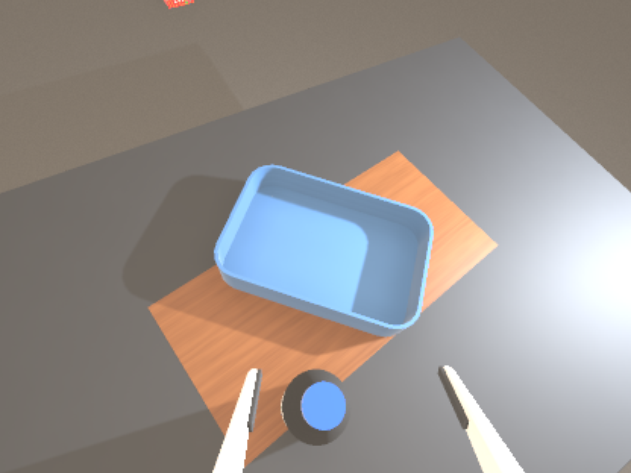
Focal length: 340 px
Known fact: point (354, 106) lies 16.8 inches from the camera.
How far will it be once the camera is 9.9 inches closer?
That would be 6.9 inches.

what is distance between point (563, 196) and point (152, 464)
18.7 inches

